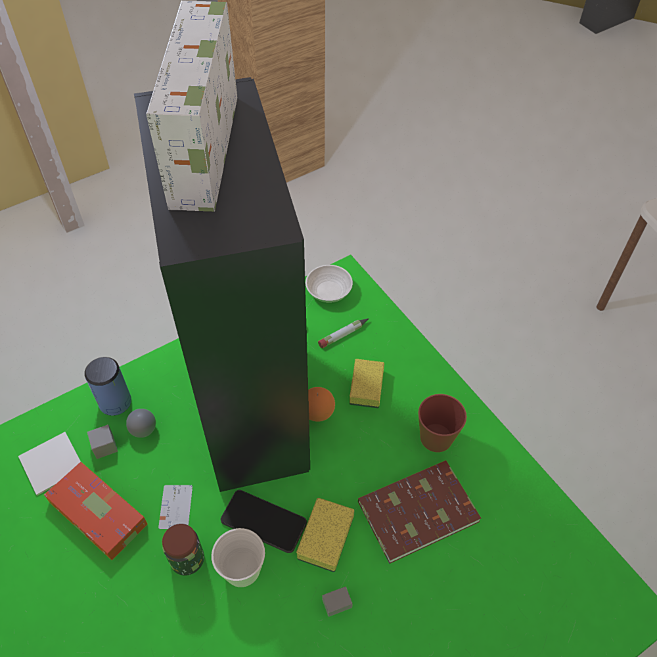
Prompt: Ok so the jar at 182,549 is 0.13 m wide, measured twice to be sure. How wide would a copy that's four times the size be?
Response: 0.52 m.

